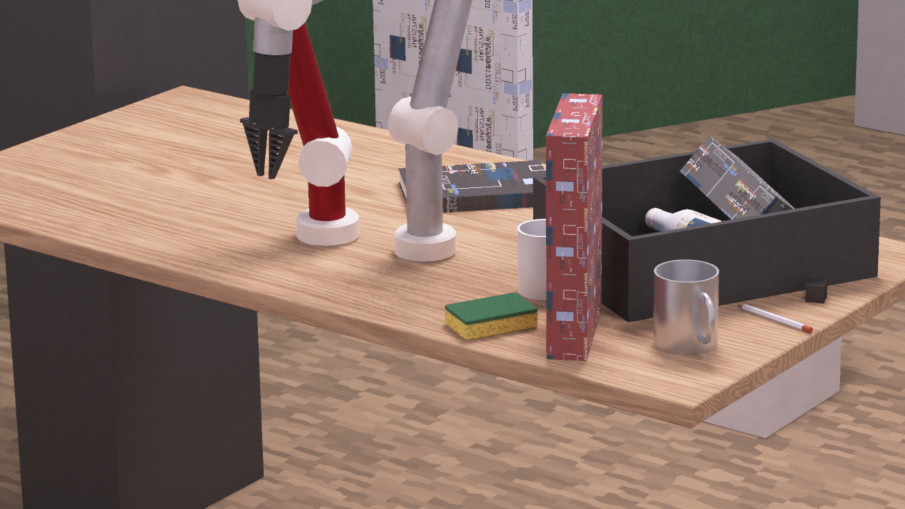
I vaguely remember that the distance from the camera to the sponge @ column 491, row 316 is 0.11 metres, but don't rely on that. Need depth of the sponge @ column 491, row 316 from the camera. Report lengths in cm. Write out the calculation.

Actual size: about 12.4 cm
Edge pixels: (446, 324), (536, 307)
Apparent size = sqrt((536 - 446)^2 + (324 - 307)^2) = 92 px
Focal length: about 2910 px
Depth = focal length * actual size / apparent size = 2910 * 12.4 / 92 = 392.2 cm
